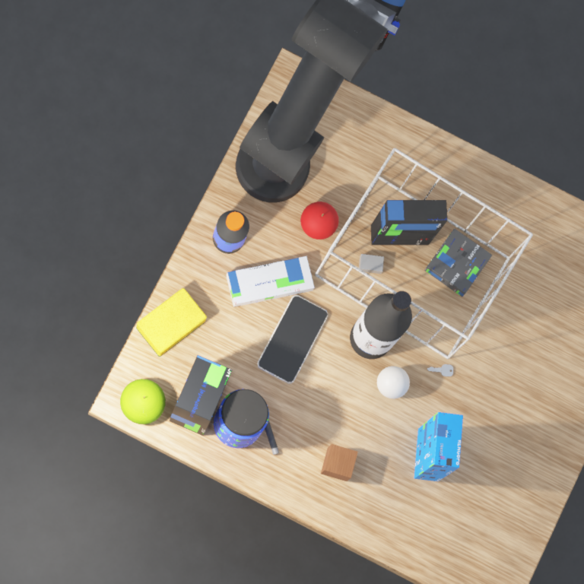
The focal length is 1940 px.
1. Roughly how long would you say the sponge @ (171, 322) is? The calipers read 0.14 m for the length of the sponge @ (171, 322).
It's 0.14 m long.
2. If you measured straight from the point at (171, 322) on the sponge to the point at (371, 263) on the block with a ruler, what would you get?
0.49 m
